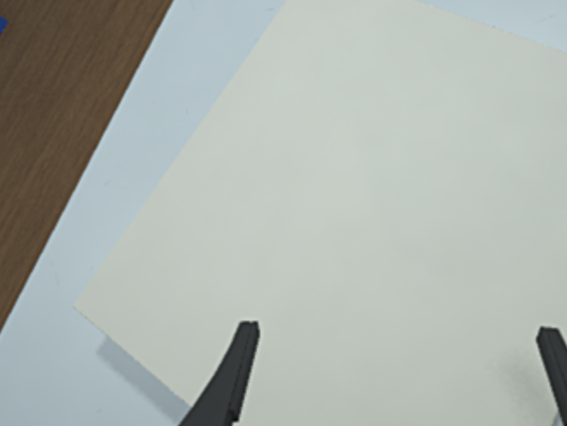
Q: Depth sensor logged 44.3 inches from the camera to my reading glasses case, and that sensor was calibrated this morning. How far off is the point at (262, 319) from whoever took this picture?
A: 8.3 inches
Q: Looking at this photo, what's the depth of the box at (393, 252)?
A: 7.7 inches
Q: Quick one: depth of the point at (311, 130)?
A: 9 inches
